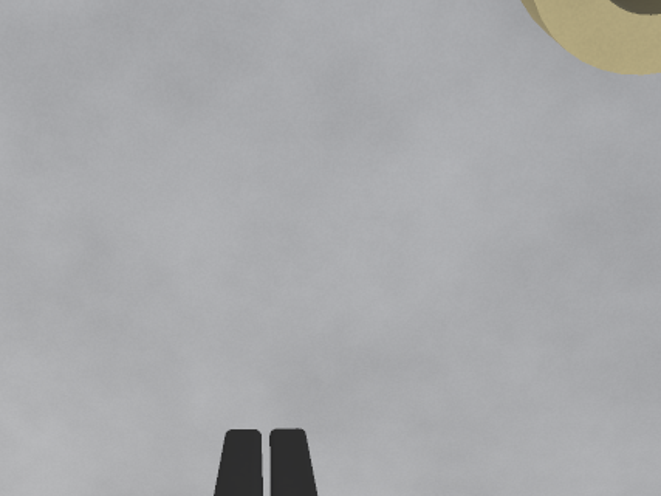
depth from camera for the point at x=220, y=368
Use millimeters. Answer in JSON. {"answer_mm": 283}
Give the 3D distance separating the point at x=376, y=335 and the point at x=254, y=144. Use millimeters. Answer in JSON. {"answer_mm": 77}
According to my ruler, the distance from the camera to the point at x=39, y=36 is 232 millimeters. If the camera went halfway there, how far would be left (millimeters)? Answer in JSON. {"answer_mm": 116}
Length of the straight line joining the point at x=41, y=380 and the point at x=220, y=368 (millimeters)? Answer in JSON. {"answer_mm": 62}
